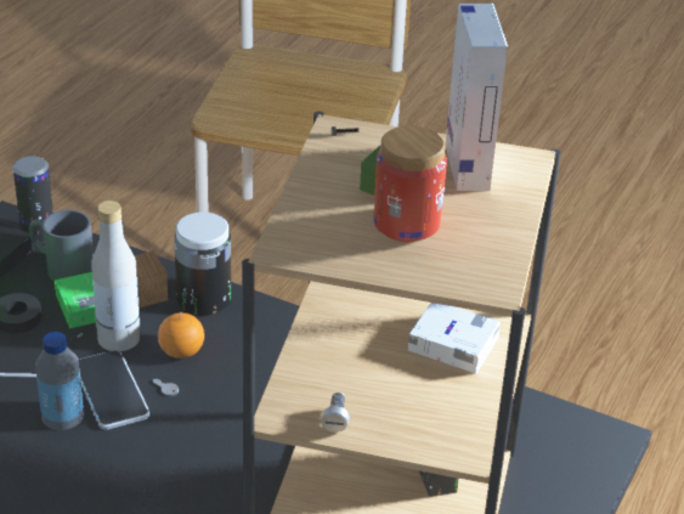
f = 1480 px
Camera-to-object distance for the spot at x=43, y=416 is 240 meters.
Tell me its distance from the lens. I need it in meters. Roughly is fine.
Roughly 2 meters. The 240 meters figure must have the wrong number or unit.
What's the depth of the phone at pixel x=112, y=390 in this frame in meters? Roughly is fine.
2 meters
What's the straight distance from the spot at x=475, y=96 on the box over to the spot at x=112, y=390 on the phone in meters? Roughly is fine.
0.8 meters
